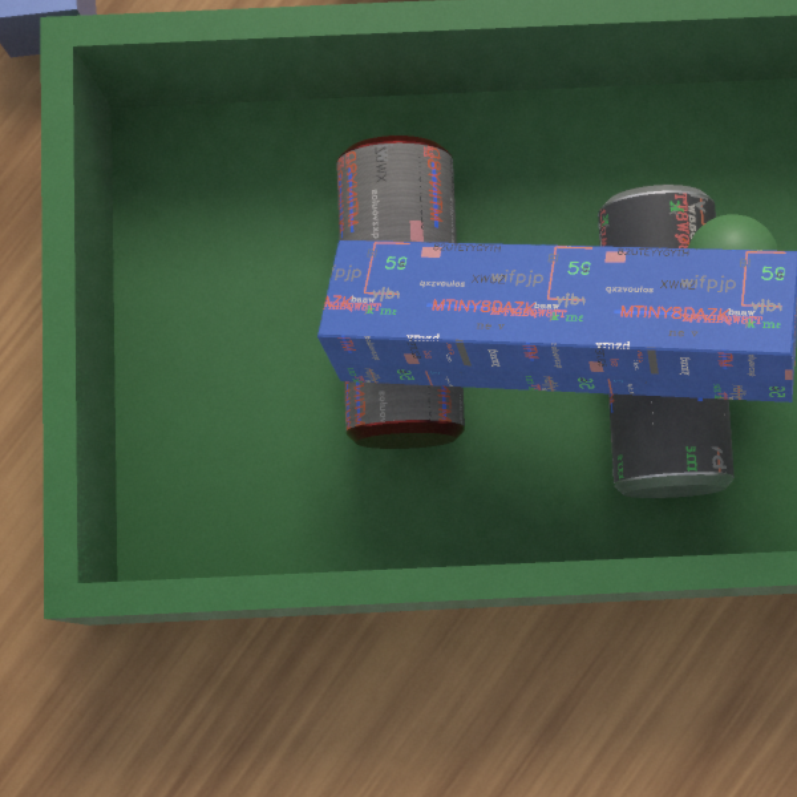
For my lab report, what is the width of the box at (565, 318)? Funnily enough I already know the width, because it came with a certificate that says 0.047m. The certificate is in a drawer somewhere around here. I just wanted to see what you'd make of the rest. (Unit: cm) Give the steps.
True size ≈ 4.7 cm (from the question)
No estimate is needed, so the answer is 4.7 cm.
